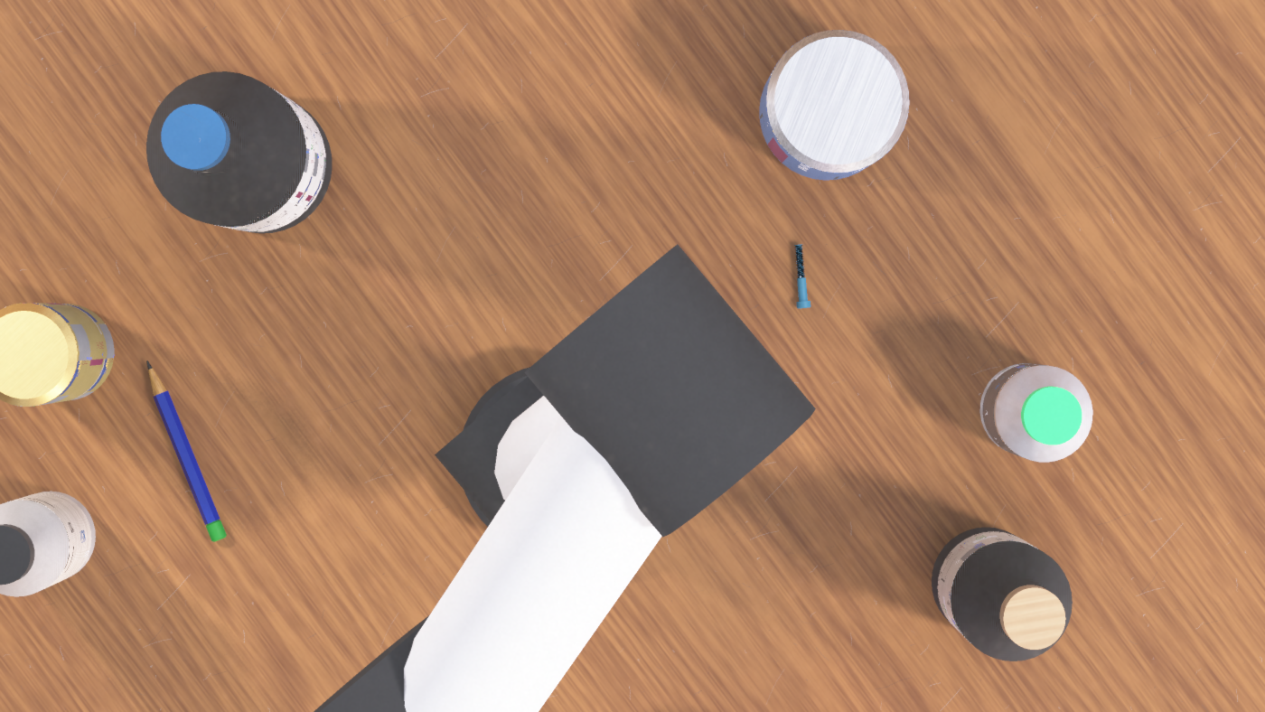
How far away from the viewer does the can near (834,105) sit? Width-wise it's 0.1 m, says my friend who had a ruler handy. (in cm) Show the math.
Real size = 10.0 cm (your figure)
Opposite edges: (771, 74), (898, 137)
Apparent size = sqrt((898 - 771)^2 + (137 - 74)^2) = 142 px
Focal length: about 3480 px
Distance from the camera = focal length * real size / apparent size = 3480 * 10.0 / 142 = 245.1 cm
